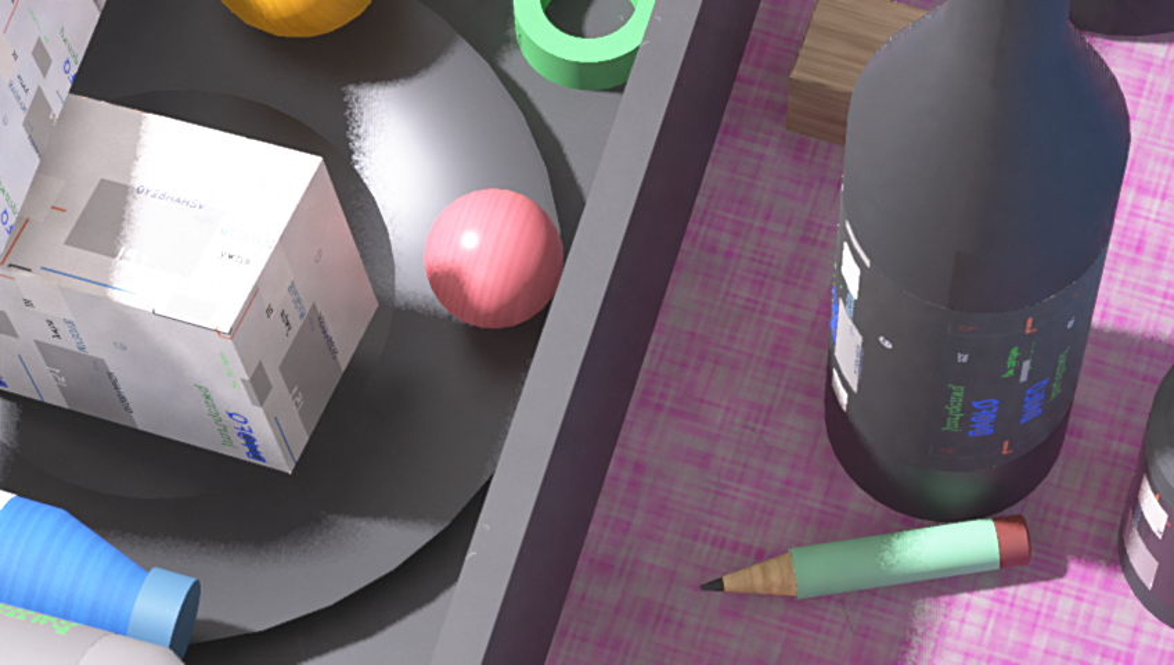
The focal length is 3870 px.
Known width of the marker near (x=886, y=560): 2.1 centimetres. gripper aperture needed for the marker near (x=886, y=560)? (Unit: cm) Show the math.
Actual size ≈ 2.1 cm (as stated)
There's nothing to calculate: the width is 2.1 cm.
